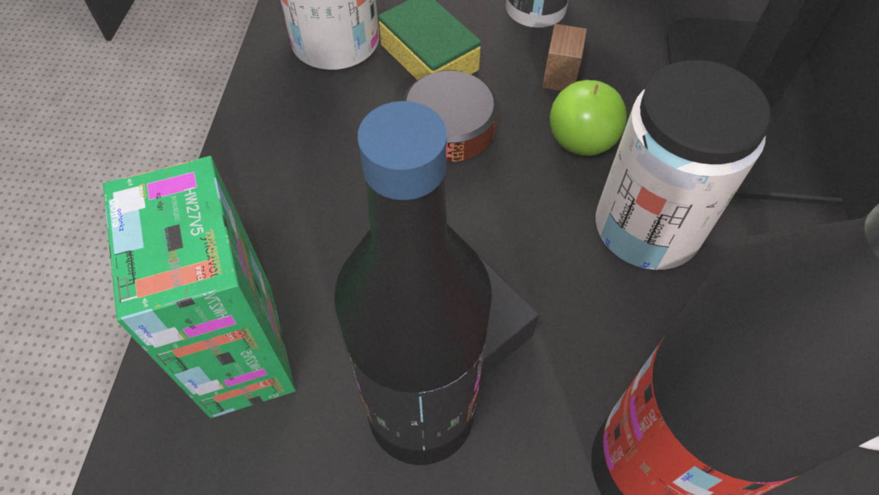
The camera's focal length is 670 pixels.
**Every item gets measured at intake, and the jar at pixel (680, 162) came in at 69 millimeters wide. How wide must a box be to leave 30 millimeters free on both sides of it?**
129 millimeters.

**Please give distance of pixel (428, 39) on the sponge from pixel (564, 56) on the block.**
About 101 millimeters.

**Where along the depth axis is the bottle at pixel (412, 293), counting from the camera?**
About 223 millimeters.

